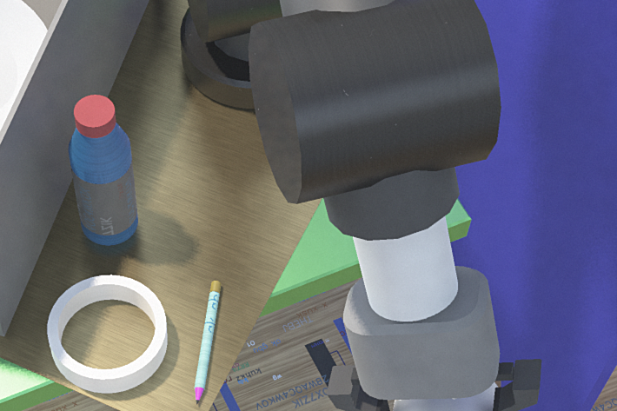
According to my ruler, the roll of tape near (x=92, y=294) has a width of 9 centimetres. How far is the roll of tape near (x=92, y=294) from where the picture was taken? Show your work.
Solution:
Actual span = 9.0 cm (your figure)
Endpoints: (50, 345), (165, 322)
Span in the image = sqrt((165 - 50)**2 + (345 - 322)**2) = 117 px
Focal length ~ 1280 px
Depth = focal length * actual span / span in the image = 1280 * 9.0 / 117 = 98.5 cm
